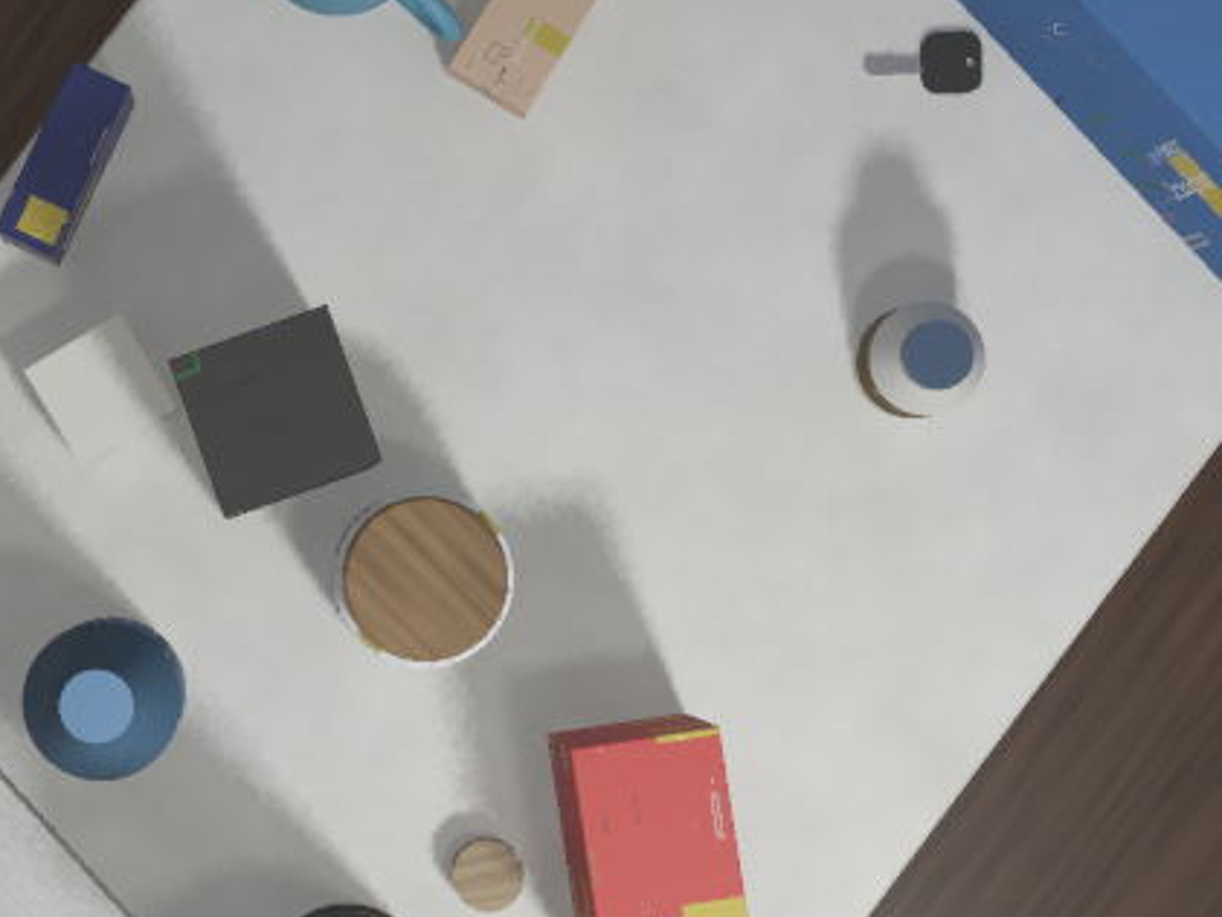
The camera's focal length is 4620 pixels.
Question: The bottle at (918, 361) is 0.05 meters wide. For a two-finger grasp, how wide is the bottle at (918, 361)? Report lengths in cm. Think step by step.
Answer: Physical span: about 5.0 cm (given)
There's nothing to calculate: the width is 5.0 cm.
